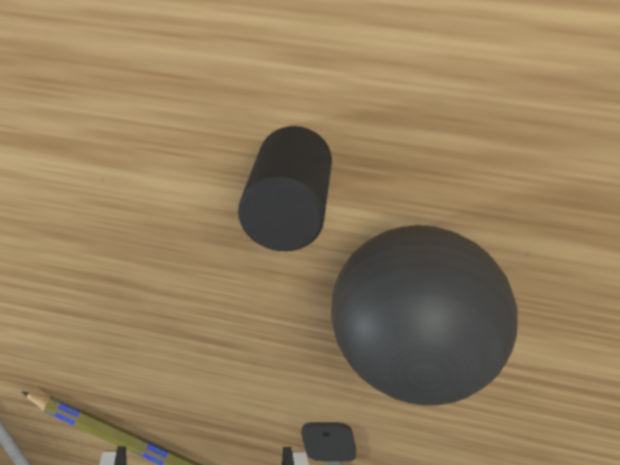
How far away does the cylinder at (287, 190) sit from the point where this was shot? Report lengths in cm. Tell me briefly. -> Roughly 19.7 cm from the viewpoint.
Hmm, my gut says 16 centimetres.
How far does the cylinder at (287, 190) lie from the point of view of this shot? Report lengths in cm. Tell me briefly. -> The camera is 19.7 cm from the cylinder at (287, 190).
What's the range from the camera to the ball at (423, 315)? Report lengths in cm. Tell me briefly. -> 20.4 cm, roughly.
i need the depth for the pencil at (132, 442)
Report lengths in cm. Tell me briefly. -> Maybe 34.2 cm.
